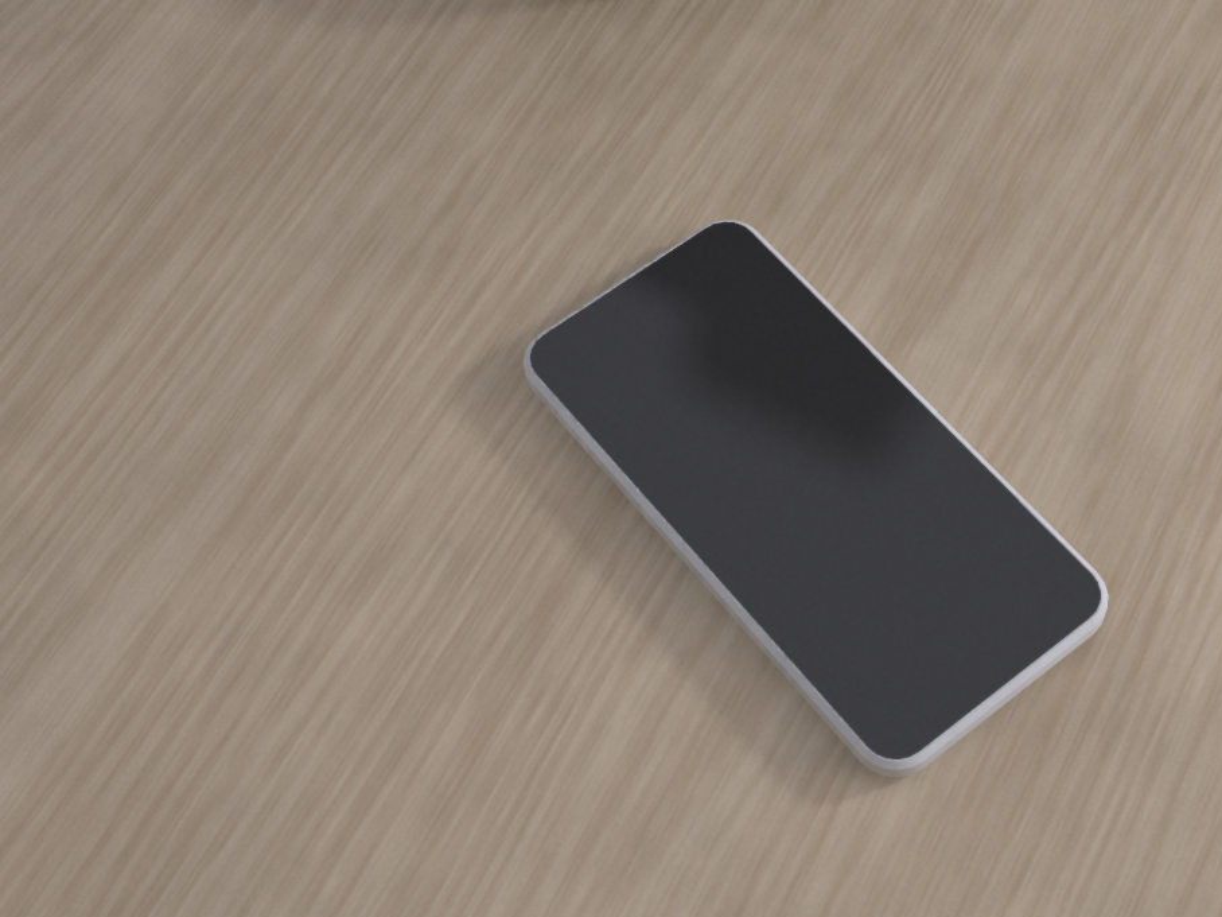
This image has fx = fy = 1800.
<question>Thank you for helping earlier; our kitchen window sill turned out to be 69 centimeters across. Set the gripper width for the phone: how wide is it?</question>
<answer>7.6 centimeters</answer>
